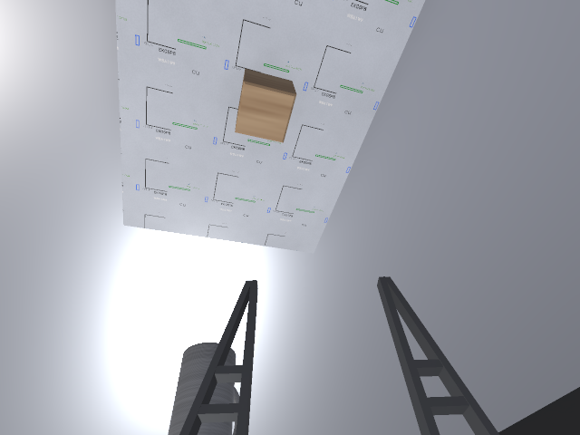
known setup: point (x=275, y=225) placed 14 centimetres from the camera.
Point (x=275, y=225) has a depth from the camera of 14 centimetres.
